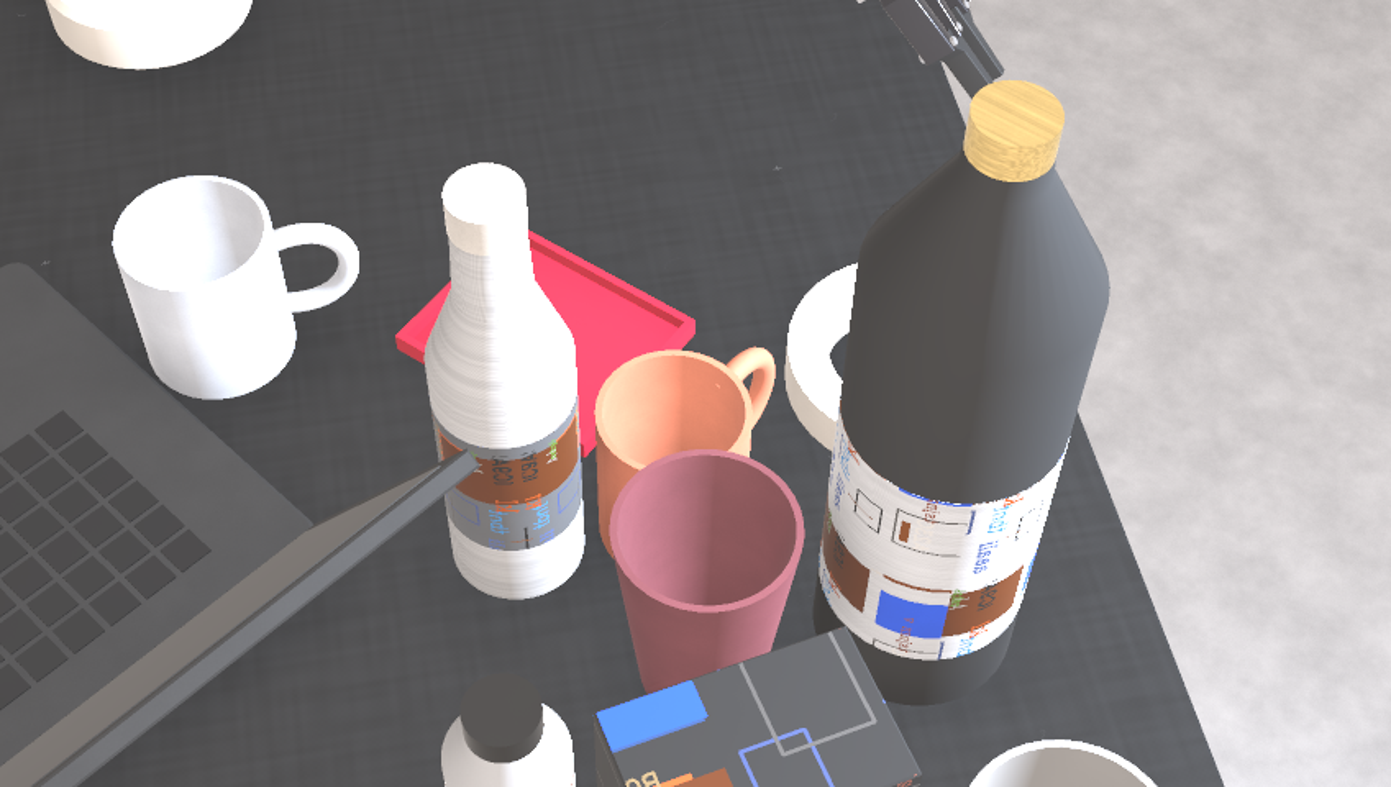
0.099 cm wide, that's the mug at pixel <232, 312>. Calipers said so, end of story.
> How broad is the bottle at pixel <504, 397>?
~0.058 metres.
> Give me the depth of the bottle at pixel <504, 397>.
~0.75 metres.
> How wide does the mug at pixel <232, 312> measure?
About 0.099 metres, going by the photo. Is 0.099 cm a typo?
